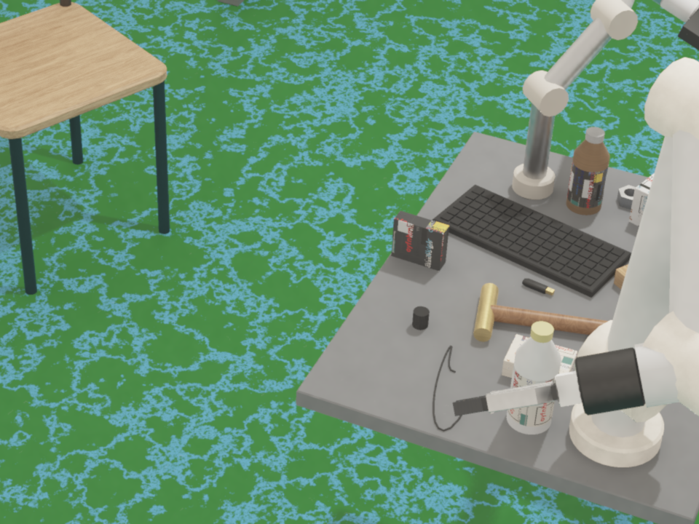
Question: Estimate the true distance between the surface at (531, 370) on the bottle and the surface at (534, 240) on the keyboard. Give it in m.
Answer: Approximately 0.44 m

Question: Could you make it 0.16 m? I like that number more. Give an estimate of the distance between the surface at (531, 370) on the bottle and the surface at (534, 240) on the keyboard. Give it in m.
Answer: Approximately 0.44 m

